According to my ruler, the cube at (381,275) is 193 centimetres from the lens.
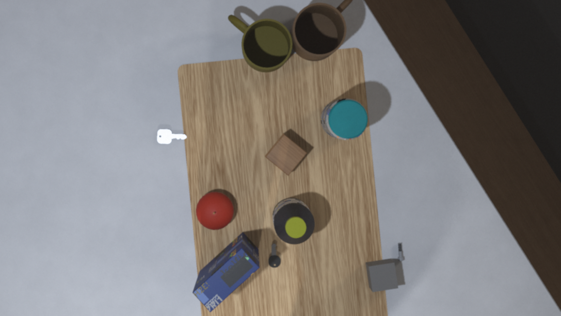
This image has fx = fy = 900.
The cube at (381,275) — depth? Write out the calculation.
Distance from the camera ≈ 193.0 cm (your figure)
No estimate is needed, so the answer is 193.0 cm.
